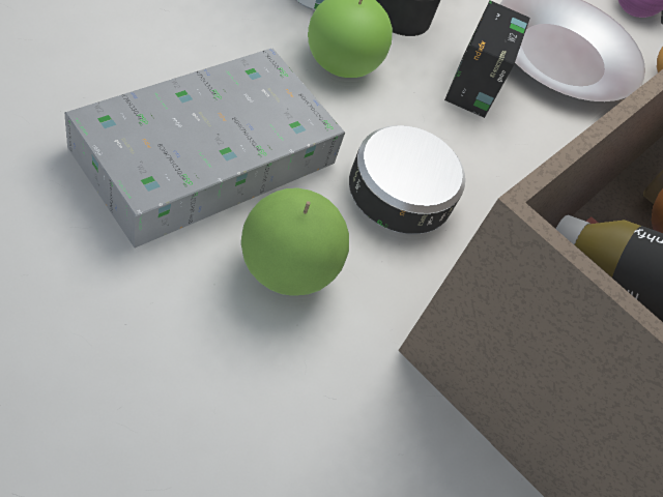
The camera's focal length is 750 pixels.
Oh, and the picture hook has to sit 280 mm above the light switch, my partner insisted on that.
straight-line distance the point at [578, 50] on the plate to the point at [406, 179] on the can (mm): 307
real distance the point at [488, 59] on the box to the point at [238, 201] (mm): 241
